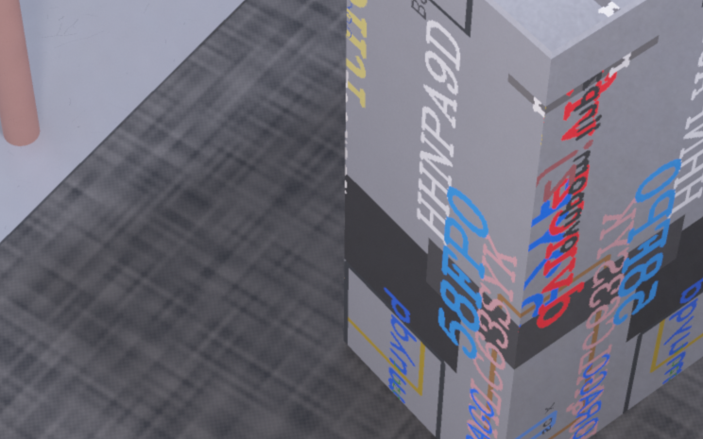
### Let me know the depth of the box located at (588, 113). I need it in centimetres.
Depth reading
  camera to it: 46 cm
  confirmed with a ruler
46 cm

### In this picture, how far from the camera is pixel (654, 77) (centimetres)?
46.9 cm

